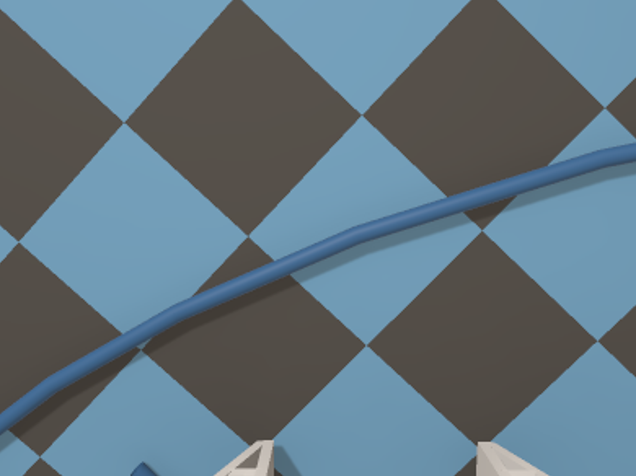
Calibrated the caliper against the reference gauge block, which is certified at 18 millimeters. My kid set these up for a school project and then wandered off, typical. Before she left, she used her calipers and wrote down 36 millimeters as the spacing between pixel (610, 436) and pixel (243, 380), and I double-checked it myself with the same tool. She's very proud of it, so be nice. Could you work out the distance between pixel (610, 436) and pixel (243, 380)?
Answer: 36 millimeters
